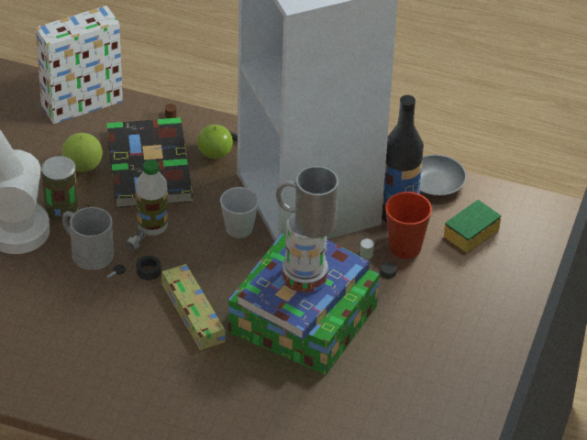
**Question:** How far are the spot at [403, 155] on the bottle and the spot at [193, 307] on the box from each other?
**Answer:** roughly 1.6 feet

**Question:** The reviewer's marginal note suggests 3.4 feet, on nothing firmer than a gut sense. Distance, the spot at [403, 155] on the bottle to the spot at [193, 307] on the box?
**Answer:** roughly 1.6 feet

